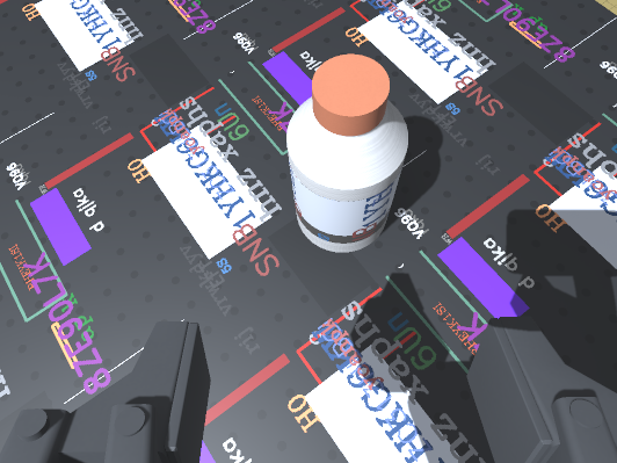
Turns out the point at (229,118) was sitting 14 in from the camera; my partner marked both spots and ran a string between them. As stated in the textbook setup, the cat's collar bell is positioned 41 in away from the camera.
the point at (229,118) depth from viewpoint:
14 in
